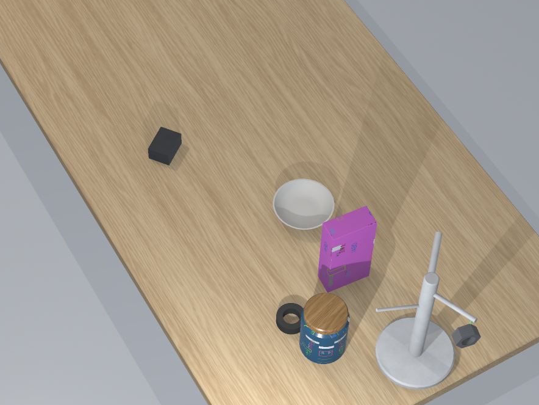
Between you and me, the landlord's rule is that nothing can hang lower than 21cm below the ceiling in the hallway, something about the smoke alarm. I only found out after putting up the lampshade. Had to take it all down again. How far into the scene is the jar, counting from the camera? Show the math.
Real size: about 8.1 cm
Edge pixels: (300, 325), (347, 331)
Size in pixels = sqrt((347 - 300)^2 + (331 - 325)^2) = 47 px
Focal length: about 1370 px
Depth = focal length * real size / size in pixels = 1370 * 8.1 / 47 = 236.1 cm
